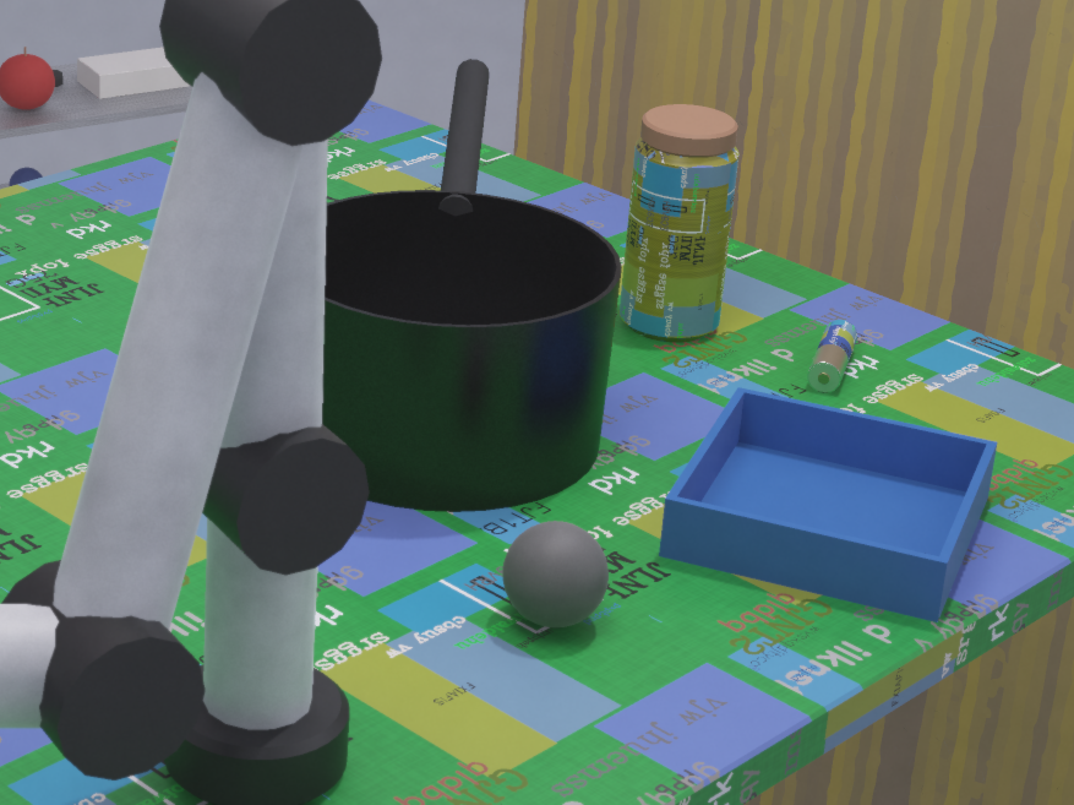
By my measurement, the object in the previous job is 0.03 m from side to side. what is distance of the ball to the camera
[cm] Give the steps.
Real span: about 5.3 cm
Edge pixels: (502, 574), (608, 574)
Apparent span = 608 - 502 = 106 px
Focal length: about 2520 px
Distance = focal length * real span / apparent span = 2520 * 5.3 / 106 = 126.0 cm
